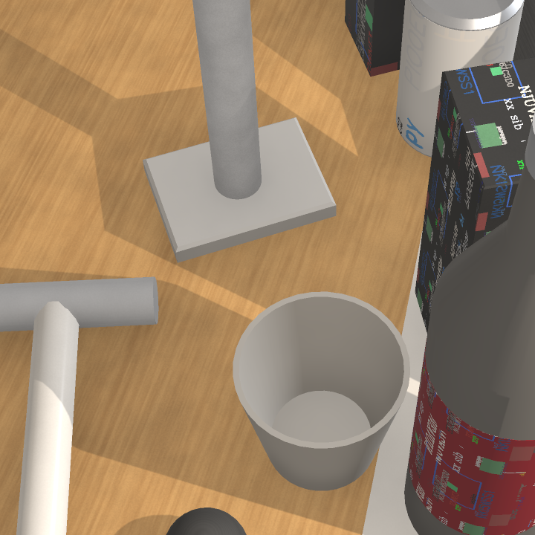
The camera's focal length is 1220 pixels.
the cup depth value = 66 centimetres
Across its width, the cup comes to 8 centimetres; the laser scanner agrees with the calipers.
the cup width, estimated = 8 centimetres
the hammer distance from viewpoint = 62 centimetres
